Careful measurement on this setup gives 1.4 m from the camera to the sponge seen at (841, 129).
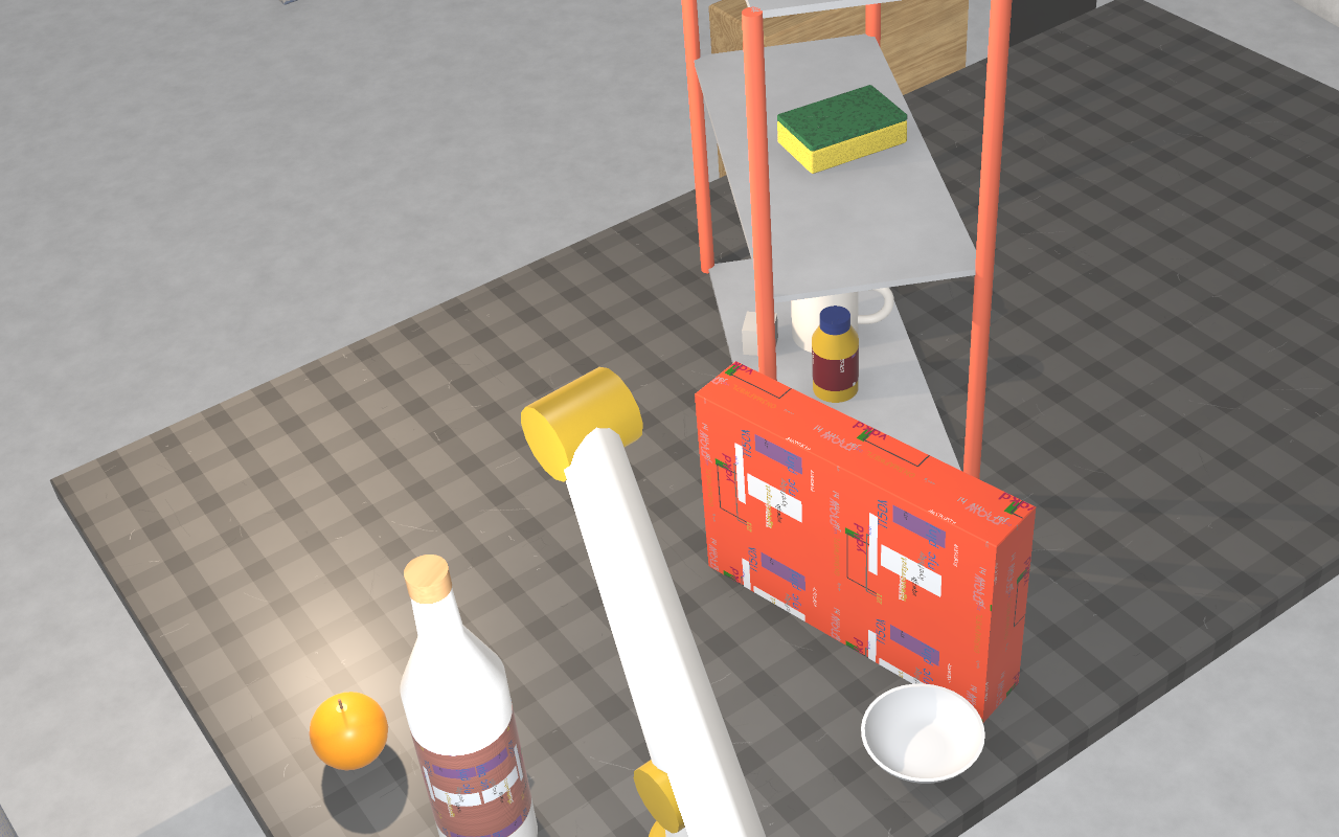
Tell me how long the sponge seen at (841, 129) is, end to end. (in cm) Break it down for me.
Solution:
Distance from the camera ≈ 140.0 cm (given)
Edges: (784, 147), (899, 109)
Apparent size = sqrt((899 - 784)^2 + (147 - 109)^2) = 121 px
Focal length ≈ 1680 px
Actual size = distance from the camera * apparent size / focal length = 140.0 * 121 / 1680 = 10.1 cm
